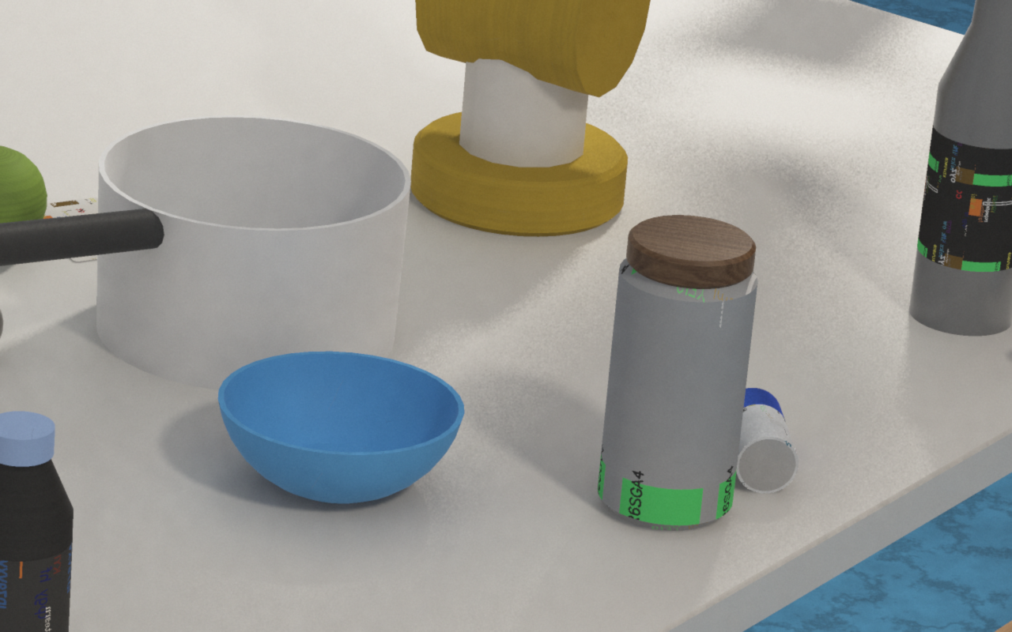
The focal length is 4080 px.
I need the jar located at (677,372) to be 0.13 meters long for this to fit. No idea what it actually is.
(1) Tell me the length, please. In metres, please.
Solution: approx. 0.16 meters
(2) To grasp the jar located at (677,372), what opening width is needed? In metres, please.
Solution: approx. 0.07 meters
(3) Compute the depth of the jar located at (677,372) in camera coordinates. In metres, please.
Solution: approx. 2.03 meters
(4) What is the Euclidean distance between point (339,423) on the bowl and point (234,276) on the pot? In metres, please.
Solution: approx. 0.1 meters
